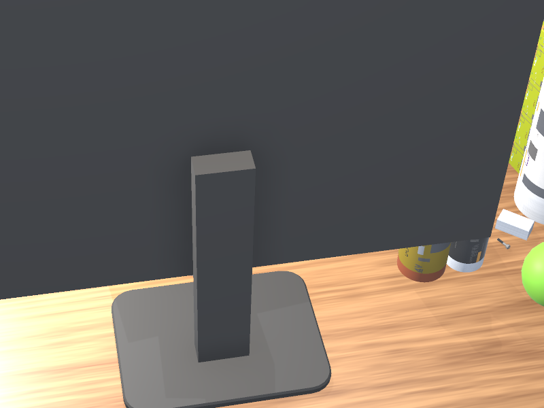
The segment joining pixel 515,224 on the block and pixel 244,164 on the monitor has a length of 46 centimeters.
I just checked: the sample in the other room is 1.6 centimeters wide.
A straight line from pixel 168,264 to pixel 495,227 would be 45 centimeters long.
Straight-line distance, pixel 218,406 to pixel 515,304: 36 centimeters.
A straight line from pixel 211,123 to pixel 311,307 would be 33 centimeters long.
